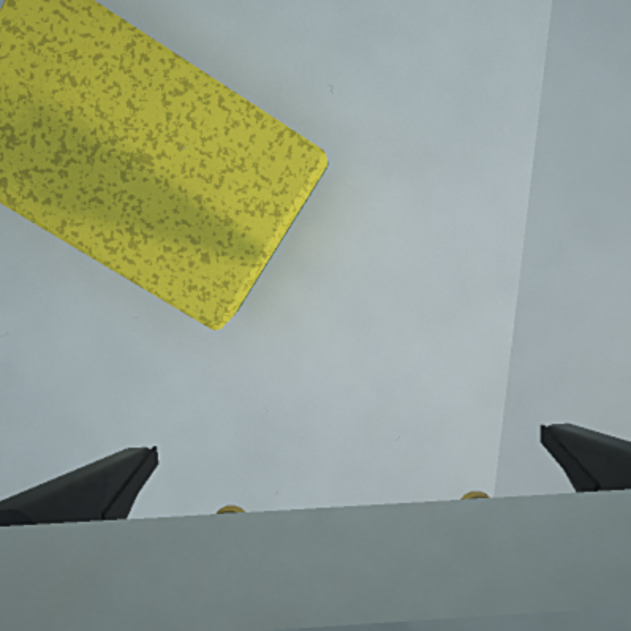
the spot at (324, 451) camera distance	20.8 cm
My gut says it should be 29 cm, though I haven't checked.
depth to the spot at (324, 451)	20.8 cm
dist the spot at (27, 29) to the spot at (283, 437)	16.9 cm
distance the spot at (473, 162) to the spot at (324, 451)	13.1 cm
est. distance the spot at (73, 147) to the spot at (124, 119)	1.9 cm
